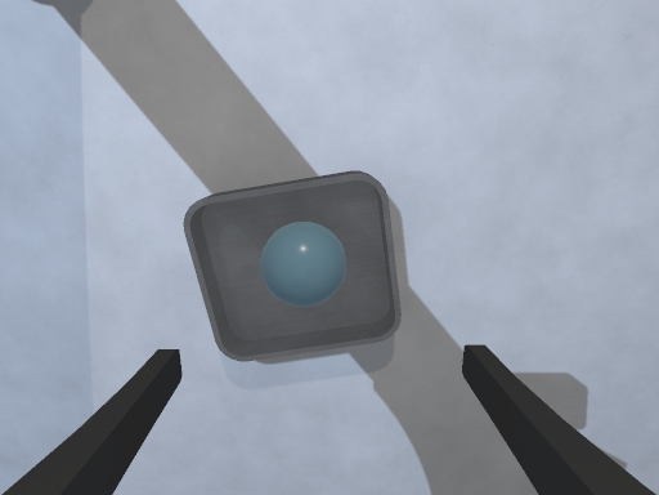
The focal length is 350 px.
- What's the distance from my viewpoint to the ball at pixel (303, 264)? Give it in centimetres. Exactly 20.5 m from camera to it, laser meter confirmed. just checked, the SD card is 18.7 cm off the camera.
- It looks closer to 20.5 cm, so I'd double-check that 20.5 m.
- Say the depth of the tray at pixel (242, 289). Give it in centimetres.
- about 26.9 cm
